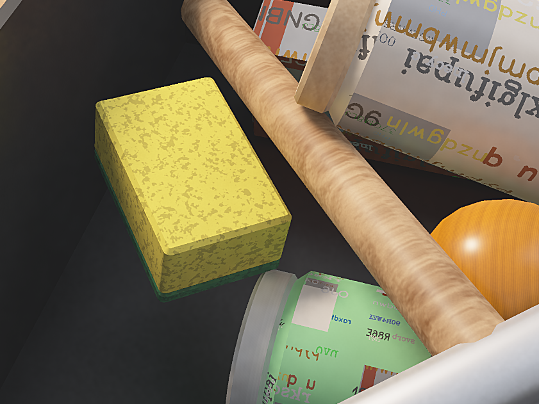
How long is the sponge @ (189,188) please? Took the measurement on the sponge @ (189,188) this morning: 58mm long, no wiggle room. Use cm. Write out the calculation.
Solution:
Actual span: about 5.8 cm, as given
There's nothing to calculate: the length is 5.8 cm.
